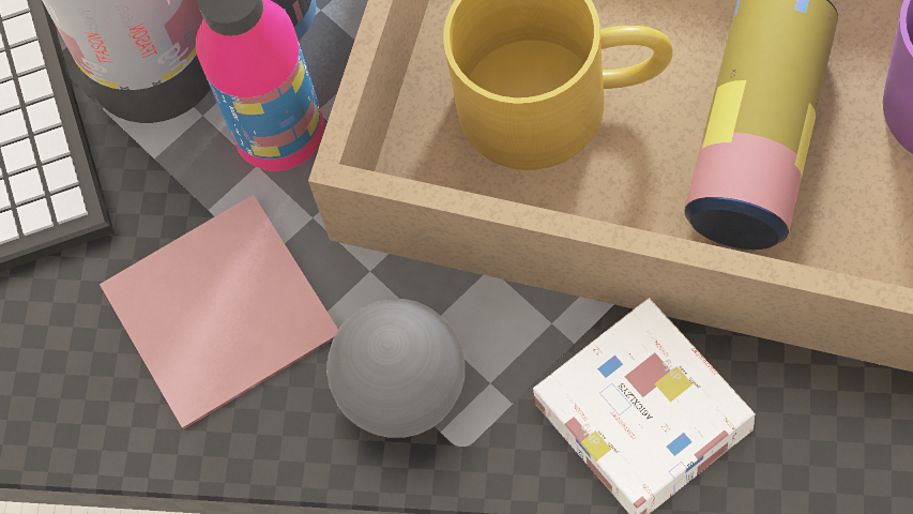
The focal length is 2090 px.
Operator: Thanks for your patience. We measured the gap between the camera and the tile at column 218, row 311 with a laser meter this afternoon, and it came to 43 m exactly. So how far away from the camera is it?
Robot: 43 m can't be right. It looks like about 43 inches.
